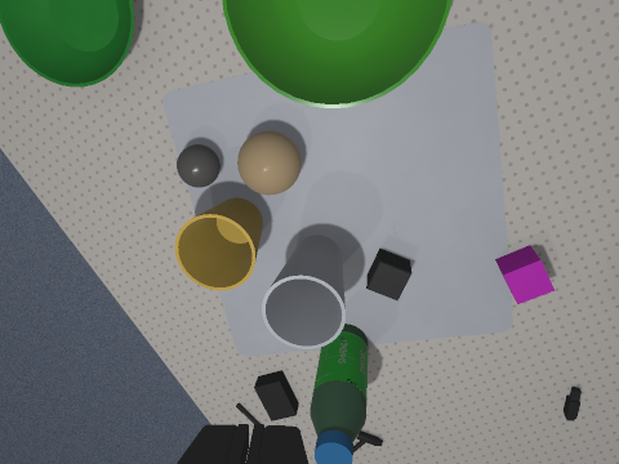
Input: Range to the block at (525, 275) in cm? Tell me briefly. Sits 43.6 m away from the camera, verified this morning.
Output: I think there's been a mix-up: it looks like 43.6 cm, not 43.6 m.
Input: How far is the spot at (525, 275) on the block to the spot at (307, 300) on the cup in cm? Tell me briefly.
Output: They're about 19.5 cm apart.
